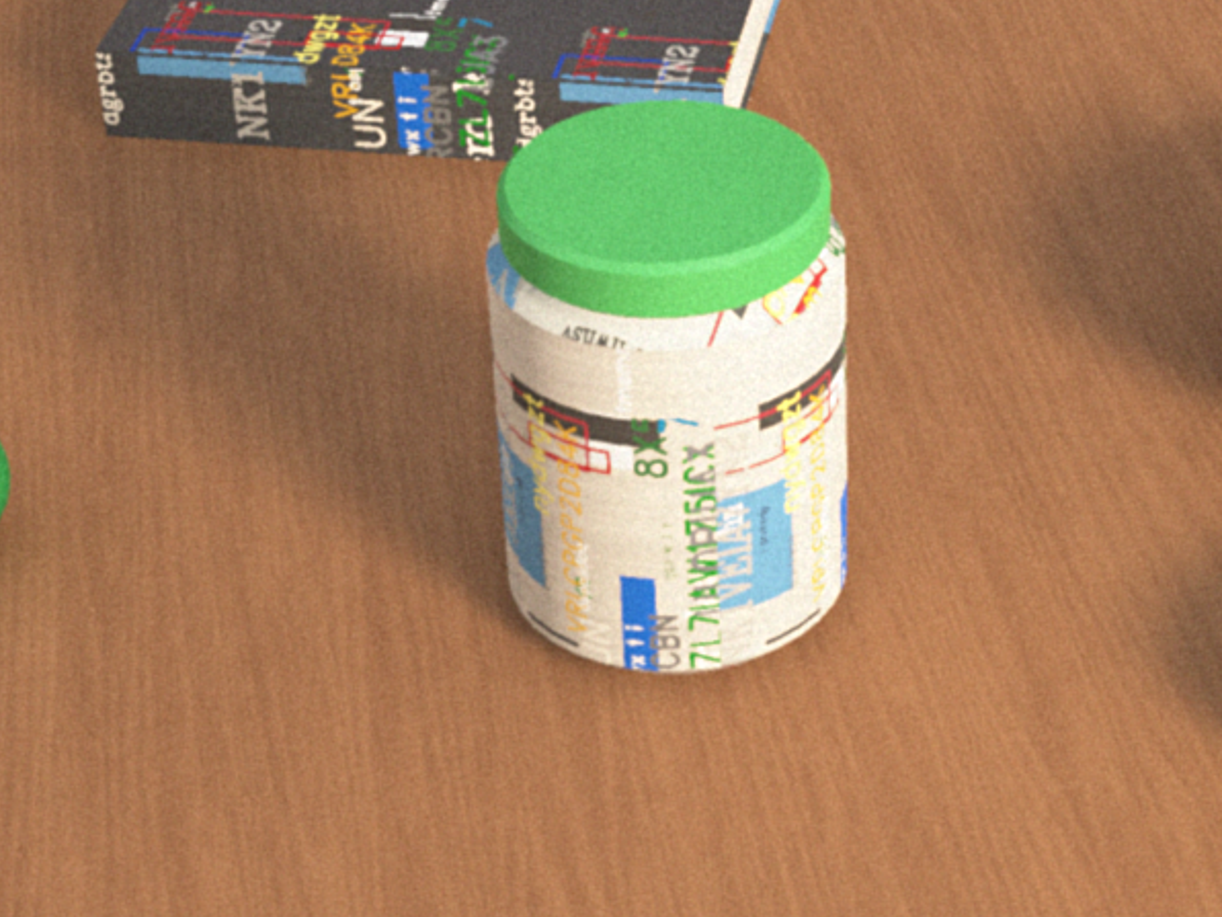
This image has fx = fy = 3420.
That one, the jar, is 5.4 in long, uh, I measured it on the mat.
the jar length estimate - 5.4 in
